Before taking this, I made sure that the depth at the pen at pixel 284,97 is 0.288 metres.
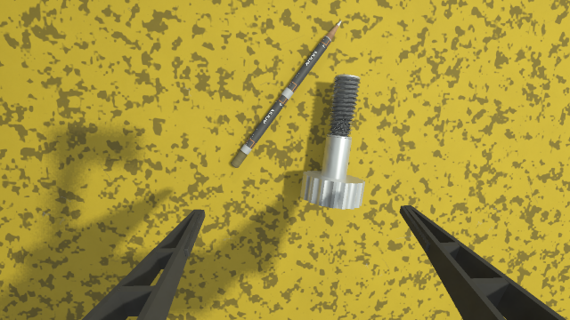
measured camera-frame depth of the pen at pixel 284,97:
0.288 metres
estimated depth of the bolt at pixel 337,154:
0.266 metres
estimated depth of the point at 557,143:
0.337 metres
